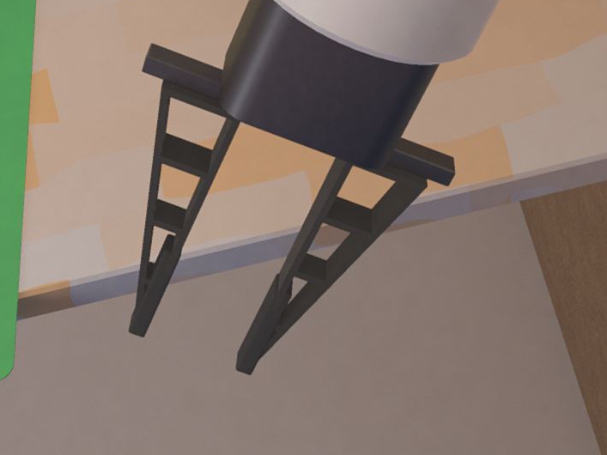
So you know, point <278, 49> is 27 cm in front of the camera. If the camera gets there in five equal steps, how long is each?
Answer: 5.4 cm
